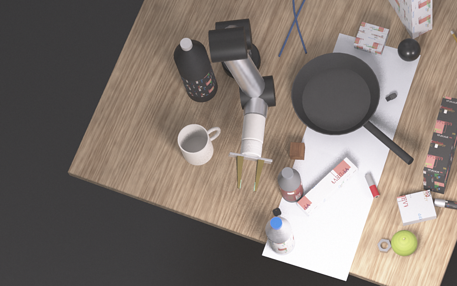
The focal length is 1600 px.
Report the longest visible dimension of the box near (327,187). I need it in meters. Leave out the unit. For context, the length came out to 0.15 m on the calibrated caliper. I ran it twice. 0.15
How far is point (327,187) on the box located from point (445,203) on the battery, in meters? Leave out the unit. 0.25
